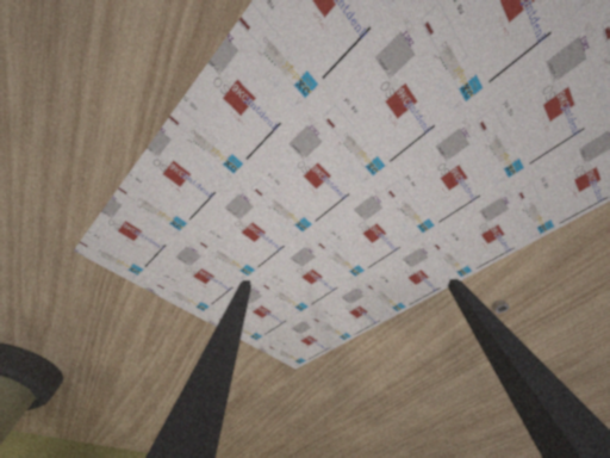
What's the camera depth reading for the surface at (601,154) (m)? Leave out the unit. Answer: 0.15
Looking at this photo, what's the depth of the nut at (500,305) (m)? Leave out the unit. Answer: 0.21
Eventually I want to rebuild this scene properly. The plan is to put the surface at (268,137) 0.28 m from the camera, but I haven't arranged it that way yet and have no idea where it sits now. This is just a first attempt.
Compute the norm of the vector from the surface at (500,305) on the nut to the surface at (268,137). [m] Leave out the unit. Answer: 0.21
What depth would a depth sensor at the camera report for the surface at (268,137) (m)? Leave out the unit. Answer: 0.14
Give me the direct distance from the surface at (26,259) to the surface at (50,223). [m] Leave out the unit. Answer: 0.04
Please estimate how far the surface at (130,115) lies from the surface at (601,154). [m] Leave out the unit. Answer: 0.25
